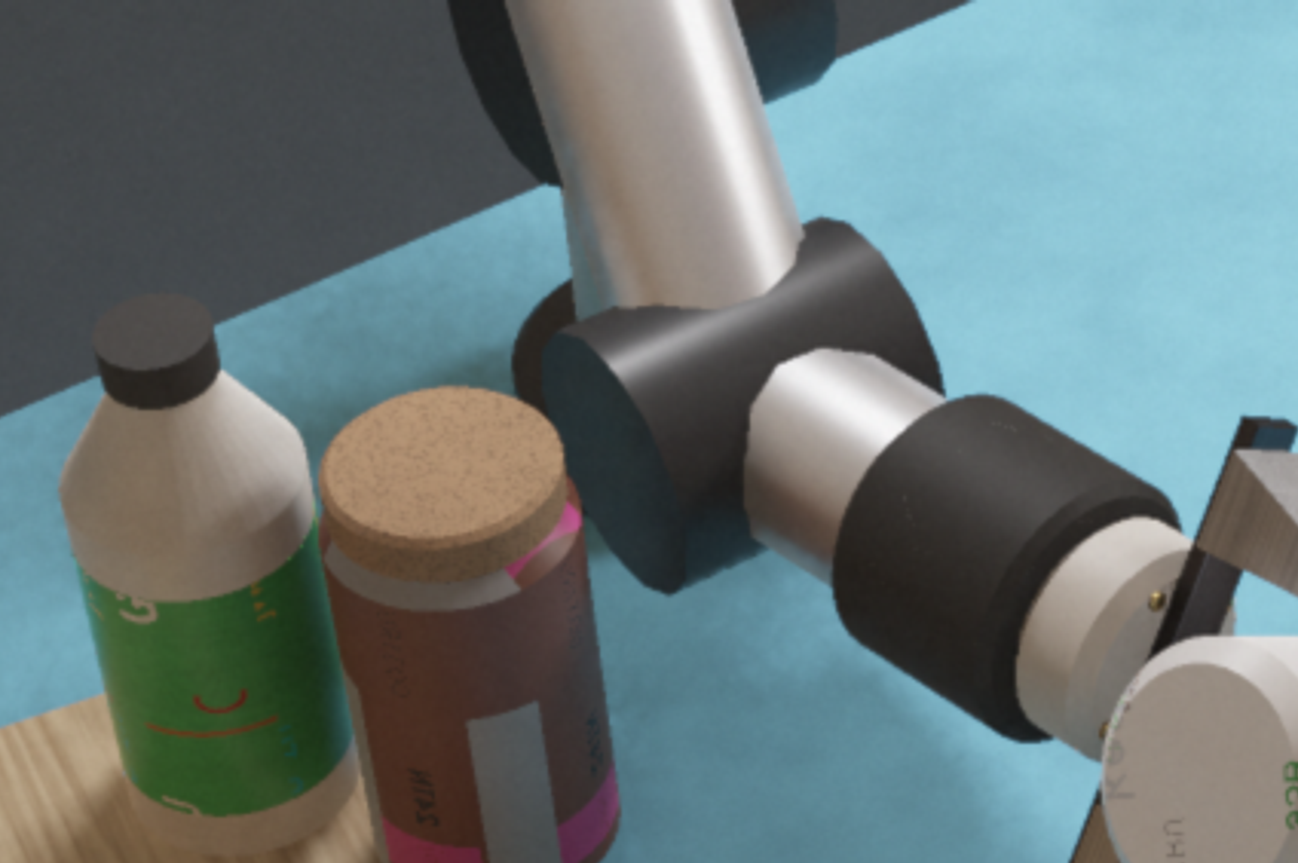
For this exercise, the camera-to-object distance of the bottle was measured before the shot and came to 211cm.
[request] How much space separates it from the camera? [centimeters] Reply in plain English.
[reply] Seen from the camera, the bottle lies at a depth of 211 centimetres.
